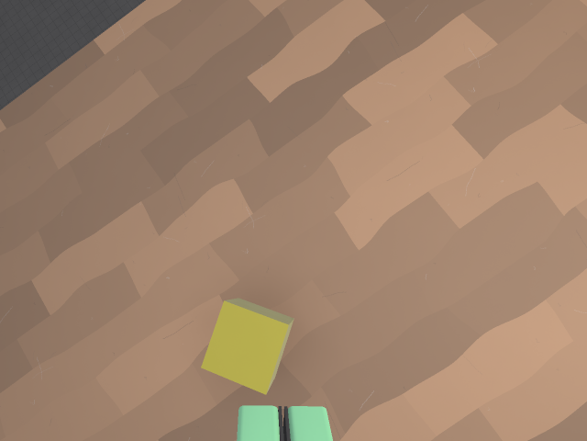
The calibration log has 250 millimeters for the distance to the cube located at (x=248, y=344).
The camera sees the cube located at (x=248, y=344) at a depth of 250 millimeters.
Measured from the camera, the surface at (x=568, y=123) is 302 millimeters away.
